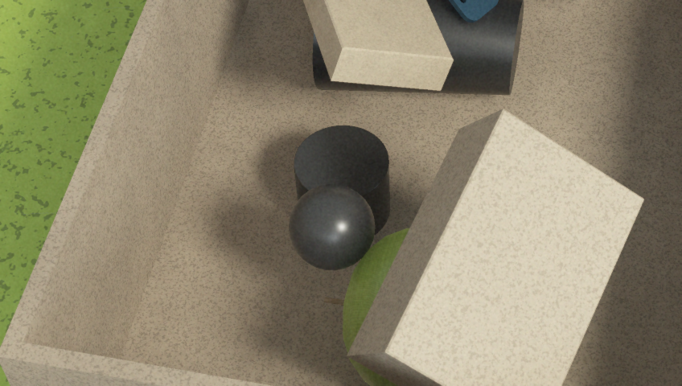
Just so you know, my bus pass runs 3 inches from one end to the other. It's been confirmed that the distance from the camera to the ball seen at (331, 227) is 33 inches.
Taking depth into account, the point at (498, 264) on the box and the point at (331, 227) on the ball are 5 inches apart.
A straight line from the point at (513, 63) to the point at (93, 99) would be 13 inches long.
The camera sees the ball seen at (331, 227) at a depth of 33 inches.
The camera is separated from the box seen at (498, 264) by 30 inches.
